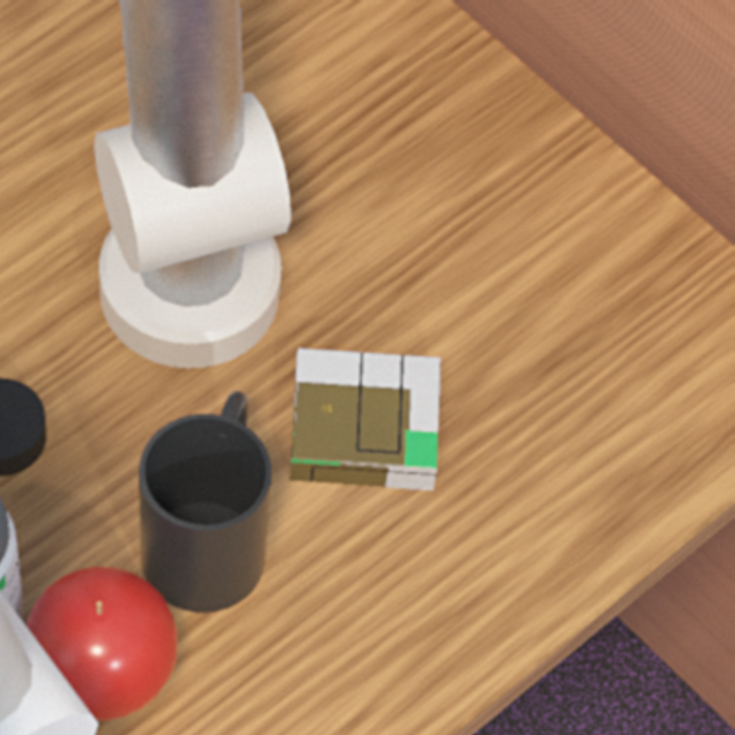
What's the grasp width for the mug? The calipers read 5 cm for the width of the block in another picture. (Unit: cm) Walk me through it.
Distance ≈ 133.8 cm
Edge pixels: (139, 501), (268, 501)
Span in the image = 268 − 139 = 129 px
Focal length ≈ 2570 px
Actual span = distance × span in the image ÷ focal length = 133.8 × 129 ÷ 2570 = 6.7 cm
